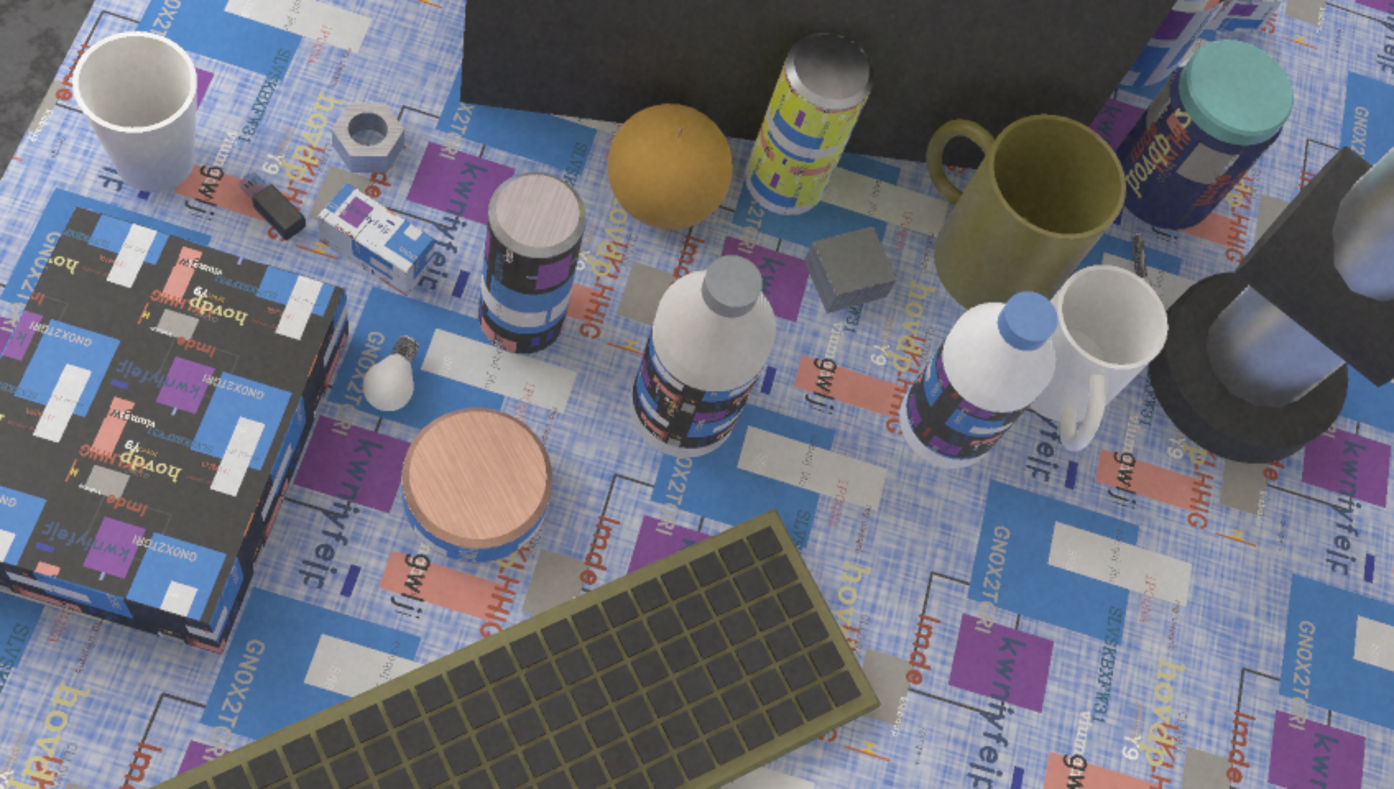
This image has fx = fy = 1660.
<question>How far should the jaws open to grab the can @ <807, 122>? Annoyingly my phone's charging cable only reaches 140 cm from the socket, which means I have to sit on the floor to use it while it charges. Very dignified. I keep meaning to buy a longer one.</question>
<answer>5 cm</answer>
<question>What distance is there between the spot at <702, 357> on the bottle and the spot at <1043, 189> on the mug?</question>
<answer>30.9 cm</answer>
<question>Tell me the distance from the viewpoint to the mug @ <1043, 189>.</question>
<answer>107.5 cm</answer>
